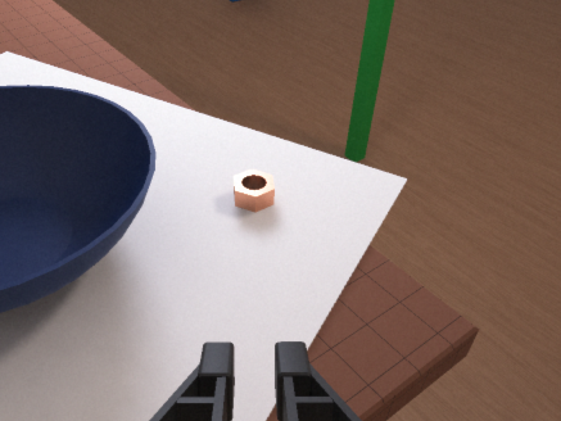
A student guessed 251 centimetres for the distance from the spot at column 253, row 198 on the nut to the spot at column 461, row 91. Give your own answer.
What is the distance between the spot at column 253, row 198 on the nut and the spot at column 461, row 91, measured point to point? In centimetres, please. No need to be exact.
219

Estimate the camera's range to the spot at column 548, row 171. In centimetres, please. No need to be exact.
191

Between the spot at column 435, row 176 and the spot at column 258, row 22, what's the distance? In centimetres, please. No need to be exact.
144

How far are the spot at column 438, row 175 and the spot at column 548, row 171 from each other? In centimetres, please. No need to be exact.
39

